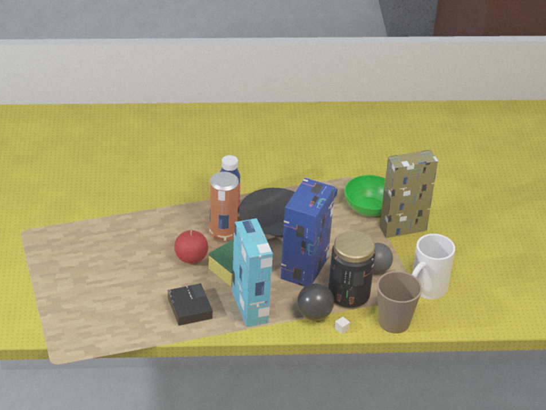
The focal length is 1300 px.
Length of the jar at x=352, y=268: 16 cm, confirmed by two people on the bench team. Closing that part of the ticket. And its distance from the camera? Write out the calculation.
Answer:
Actual size = 16.0 cm (given)
Endpoints: (348, 307), (355, 231)
Size in pixels = √((355 − 348)² + (307 − 231)²) = 76 px
Depth = focal length × actual size / size in pixels = 1300 × 16.0 / 76 = 273.7 cm
